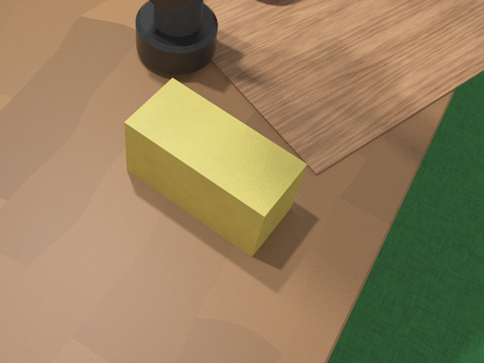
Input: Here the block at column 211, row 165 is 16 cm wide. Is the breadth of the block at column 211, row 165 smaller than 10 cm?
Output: No.
